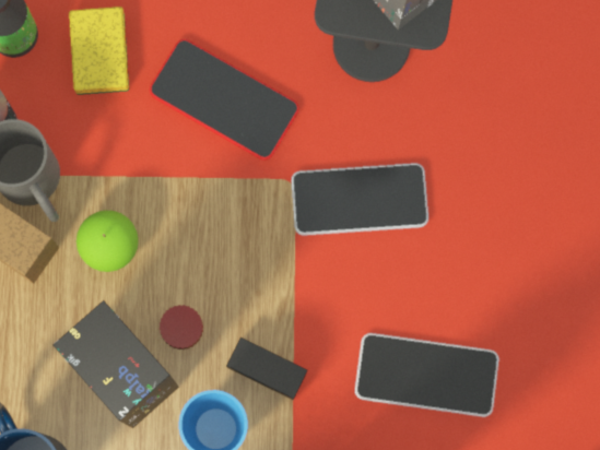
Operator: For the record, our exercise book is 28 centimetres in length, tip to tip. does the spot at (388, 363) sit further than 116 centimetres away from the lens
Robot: yes
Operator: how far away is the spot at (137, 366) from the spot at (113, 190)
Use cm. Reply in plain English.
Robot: Roughly 26 centimetres in a straight line.
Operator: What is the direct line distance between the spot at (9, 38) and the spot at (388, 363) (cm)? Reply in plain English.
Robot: My estimate is 52 centimetres.
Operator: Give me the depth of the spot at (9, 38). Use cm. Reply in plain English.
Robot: The spot at (9, 38) sits about 173 centimetres away.
